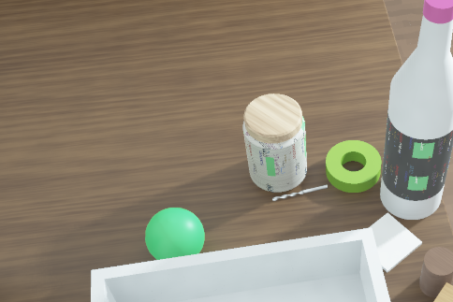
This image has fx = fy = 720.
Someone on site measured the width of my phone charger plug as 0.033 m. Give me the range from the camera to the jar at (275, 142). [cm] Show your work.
Real size ≈ 6.9 cm
Opposite edges: (246, 146), (305, 139)
Size in the image = √((305 - 246)² + (146 - 139)²) = 59 px
Depth = focal length · real size / size in the image = 720 · 6.9 / 59 = 84.2 cm
